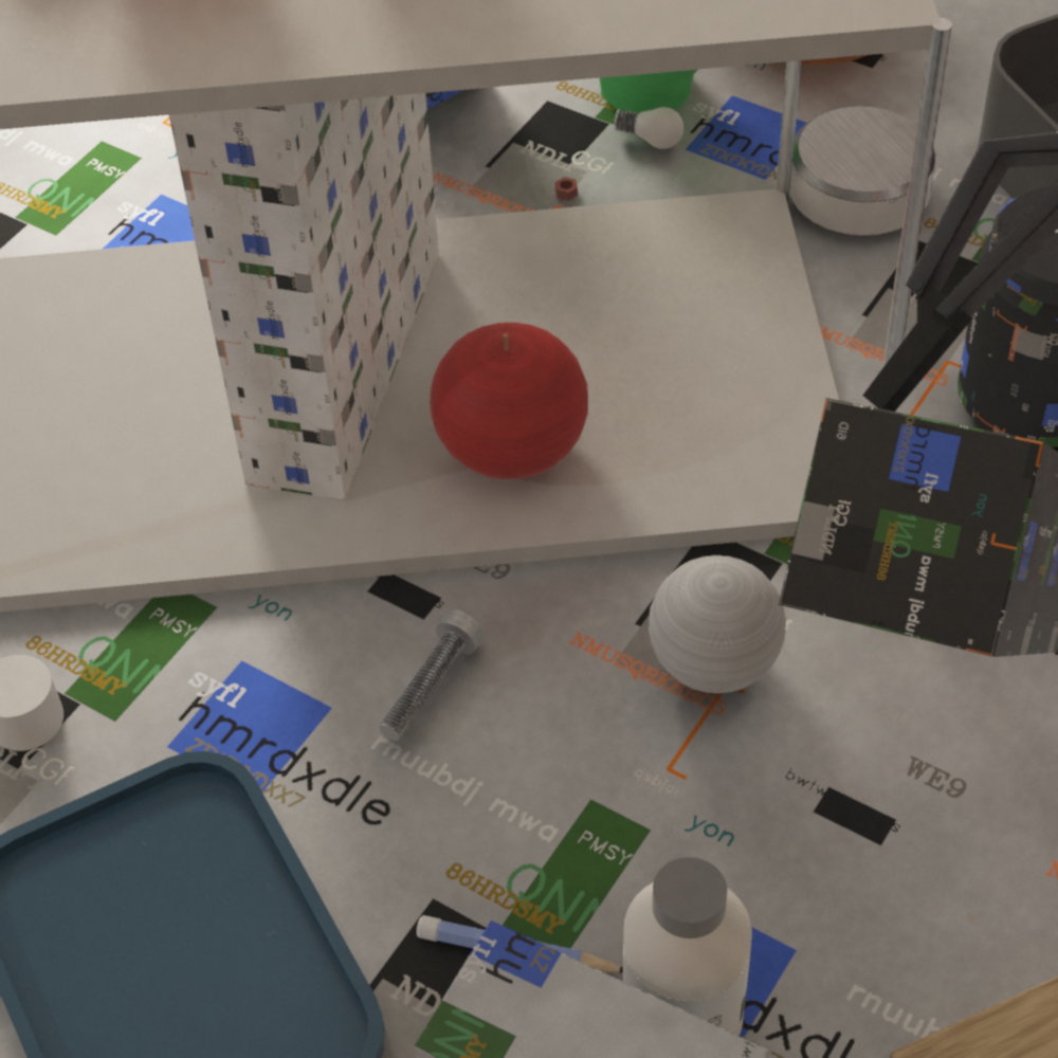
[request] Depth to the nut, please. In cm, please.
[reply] around 126.8 centimeters
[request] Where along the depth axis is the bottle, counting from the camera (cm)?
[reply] around 83.9 centimeters
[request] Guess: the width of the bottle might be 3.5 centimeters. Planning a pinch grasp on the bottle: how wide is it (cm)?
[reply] around 5.1 centimeters
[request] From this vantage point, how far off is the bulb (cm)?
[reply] around 127.5 centimeters
